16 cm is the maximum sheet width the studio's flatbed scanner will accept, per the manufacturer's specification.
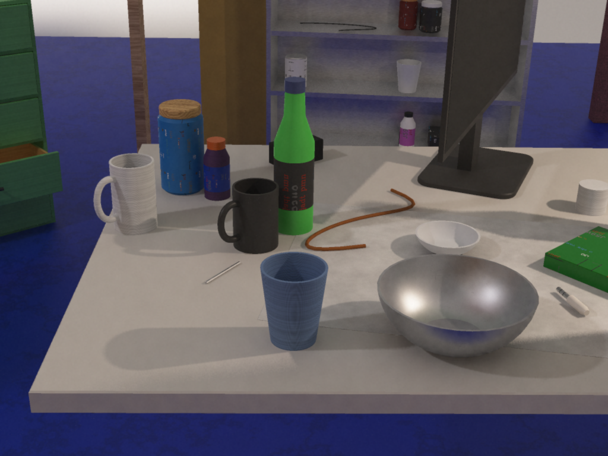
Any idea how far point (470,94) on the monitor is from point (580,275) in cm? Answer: 34.9
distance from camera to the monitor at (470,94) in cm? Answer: 137.1
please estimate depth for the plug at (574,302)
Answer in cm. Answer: 111.8
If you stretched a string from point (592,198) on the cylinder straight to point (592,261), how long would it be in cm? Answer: 21.9
